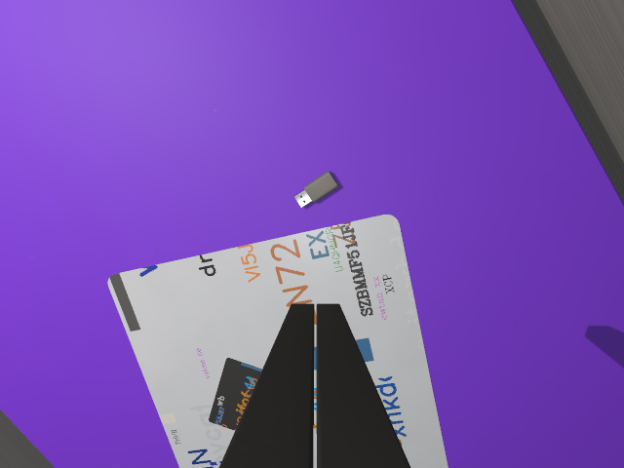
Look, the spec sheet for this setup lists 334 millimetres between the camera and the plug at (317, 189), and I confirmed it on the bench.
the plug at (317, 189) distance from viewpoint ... 334 millimetres.
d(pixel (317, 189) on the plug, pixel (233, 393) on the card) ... 242 millimetres.
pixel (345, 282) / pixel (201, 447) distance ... 264 millimetres.
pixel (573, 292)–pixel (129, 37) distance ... 461 millimetres.
